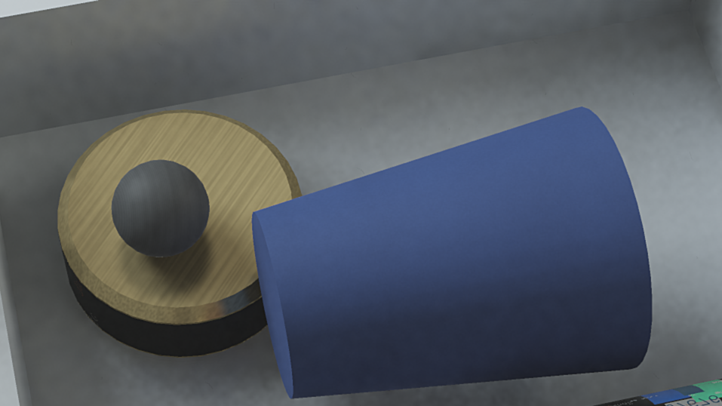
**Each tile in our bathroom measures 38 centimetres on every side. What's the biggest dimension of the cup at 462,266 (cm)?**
12.2 centimetres, roughly.

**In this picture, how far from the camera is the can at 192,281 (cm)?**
Maybe 56.4 centimetres.

